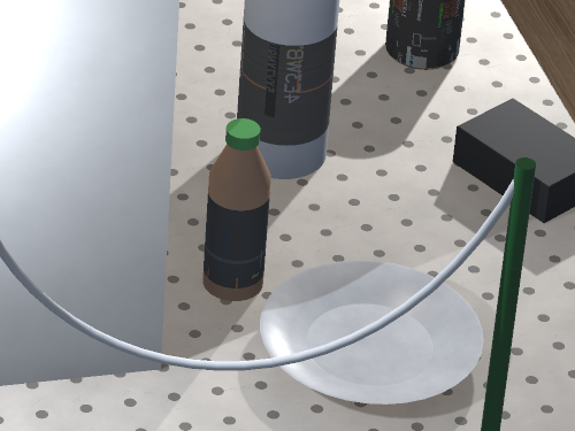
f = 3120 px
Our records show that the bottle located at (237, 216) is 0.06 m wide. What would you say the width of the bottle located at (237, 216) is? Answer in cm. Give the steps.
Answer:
True size = 6.0 cm (given)
So the width is 6.0 cm.
